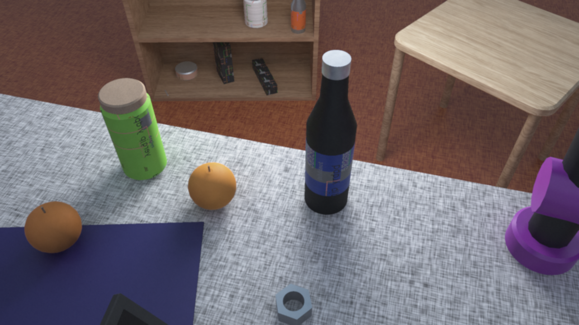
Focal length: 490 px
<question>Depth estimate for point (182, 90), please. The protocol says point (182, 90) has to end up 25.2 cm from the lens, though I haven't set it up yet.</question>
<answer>about 183.6 cm</answer>
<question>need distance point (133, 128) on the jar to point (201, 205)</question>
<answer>about 13.3 cm</answer>
